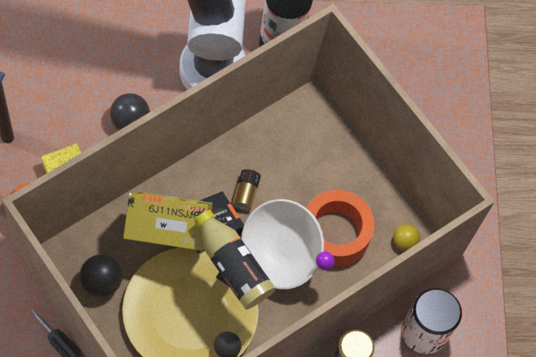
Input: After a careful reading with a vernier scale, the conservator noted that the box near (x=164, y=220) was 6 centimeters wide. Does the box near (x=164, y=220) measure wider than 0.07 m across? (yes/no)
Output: no
